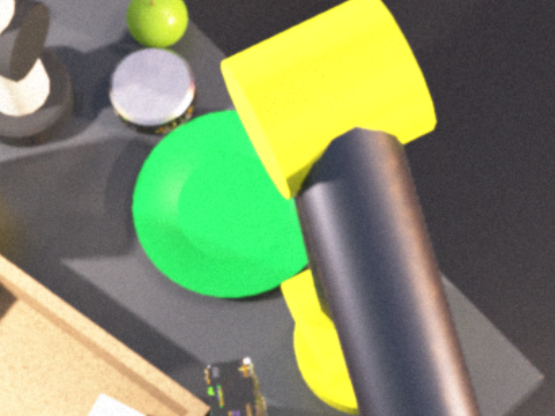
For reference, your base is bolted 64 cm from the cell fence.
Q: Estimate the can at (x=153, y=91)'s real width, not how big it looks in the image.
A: ~9 cm
